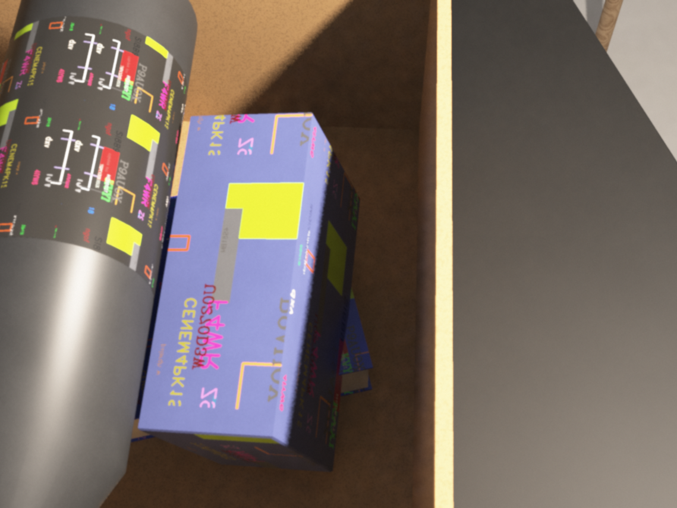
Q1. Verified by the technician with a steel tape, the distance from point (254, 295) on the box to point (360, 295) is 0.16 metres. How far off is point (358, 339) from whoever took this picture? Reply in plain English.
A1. That's 0.574 metres.

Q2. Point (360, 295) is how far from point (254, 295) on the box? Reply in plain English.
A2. The stated value is 0.16 metres.

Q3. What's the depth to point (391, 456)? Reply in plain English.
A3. 0.57 metres.

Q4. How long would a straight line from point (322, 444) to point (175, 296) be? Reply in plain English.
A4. I get 0.119 metres.

